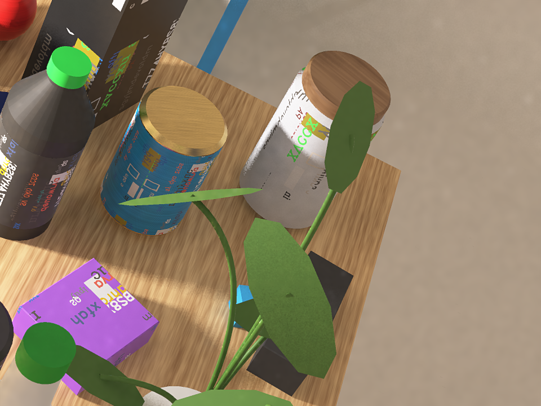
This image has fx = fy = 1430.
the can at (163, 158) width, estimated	73 millimetres
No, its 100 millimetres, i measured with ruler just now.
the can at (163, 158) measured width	100 millimetres
